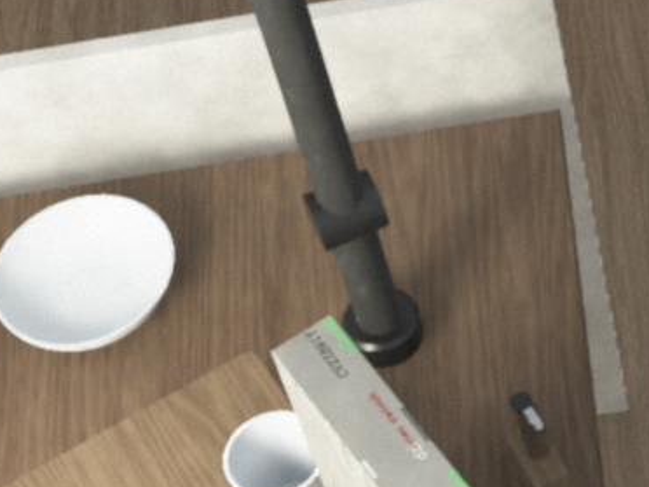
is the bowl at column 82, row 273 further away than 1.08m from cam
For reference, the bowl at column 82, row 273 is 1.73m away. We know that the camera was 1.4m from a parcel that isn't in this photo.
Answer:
Yes.
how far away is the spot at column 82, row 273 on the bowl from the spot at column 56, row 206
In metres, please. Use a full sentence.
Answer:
The spot at column 82, row 273 on the bowl and the spot at column 56, row 206 are 0.05m apart.
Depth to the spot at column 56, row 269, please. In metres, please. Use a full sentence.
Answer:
The depth of the spot at column 56, row 269 is 1.73m.
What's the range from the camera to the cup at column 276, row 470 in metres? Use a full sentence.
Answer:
In camera coordinates, the cup at column 276, row 470 has a depth of 1.57m.
